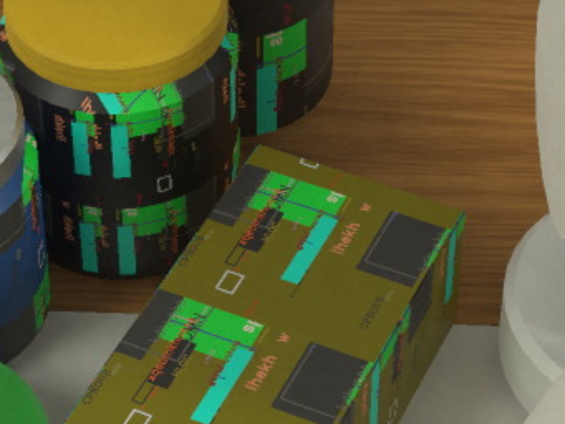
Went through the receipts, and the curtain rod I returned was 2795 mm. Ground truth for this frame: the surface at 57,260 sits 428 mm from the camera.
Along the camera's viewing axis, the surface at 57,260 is 428 mm out.
